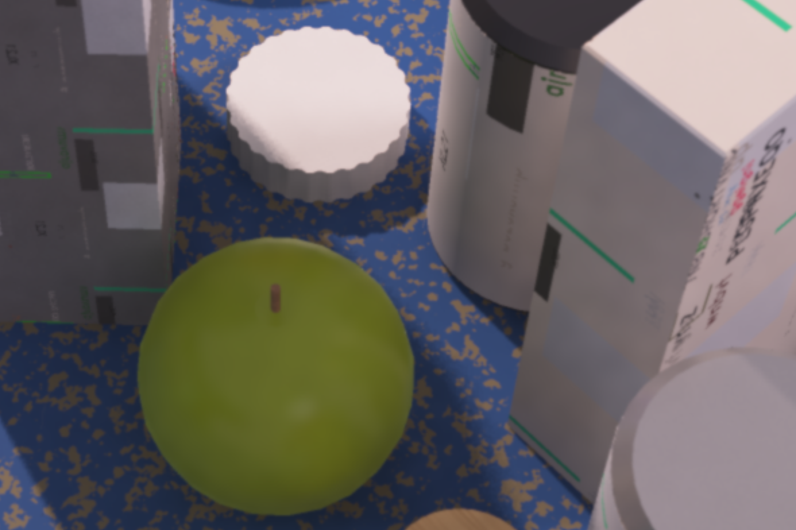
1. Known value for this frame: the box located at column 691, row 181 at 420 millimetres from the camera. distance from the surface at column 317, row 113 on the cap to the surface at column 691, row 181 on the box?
I get 201 millimetres.
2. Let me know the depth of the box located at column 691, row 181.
Depth: 420 millimetres.
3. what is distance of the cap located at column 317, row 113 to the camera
That's 609 millimetres.
